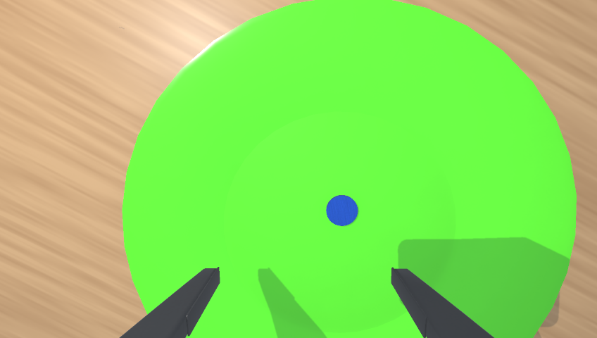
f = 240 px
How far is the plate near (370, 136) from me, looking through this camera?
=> 13.7 centimeters
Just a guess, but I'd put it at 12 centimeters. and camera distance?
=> 13.7 centimeters
